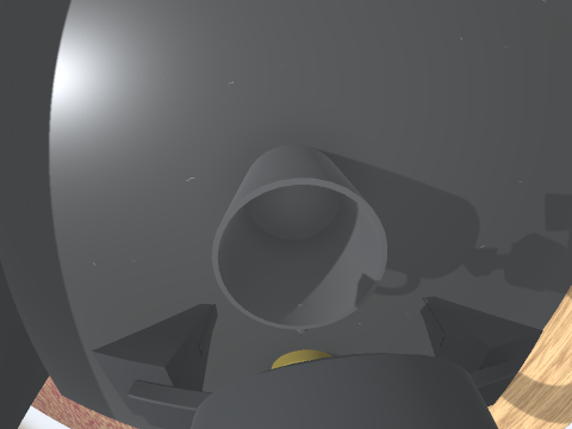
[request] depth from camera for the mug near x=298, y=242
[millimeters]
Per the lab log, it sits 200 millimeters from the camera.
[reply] 200
